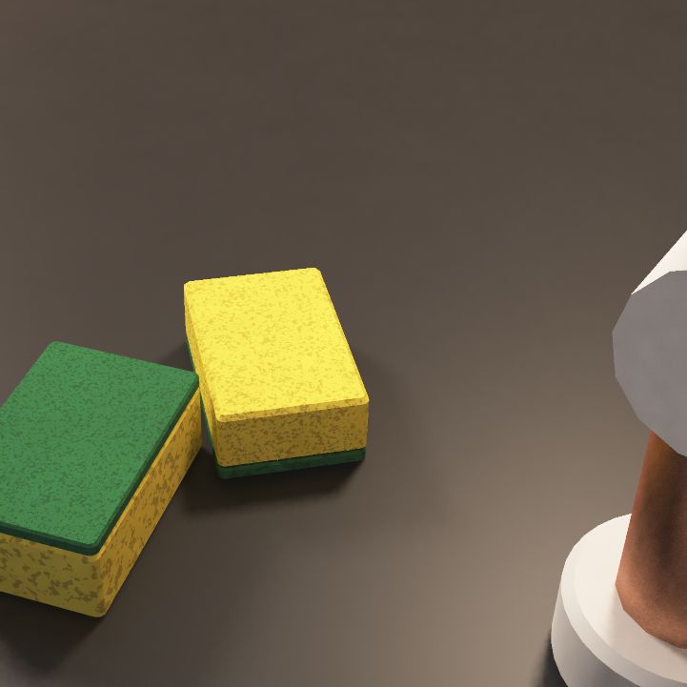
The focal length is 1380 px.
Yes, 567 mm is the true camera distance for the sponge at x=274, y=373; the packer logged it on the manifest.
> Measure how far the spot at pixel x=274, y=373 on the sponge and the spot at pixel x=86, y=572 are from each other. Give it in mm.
122 mm
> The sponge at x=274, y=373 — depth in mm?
567 mm
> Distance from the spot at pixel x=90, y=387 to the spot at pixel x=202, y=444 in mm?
60 mm
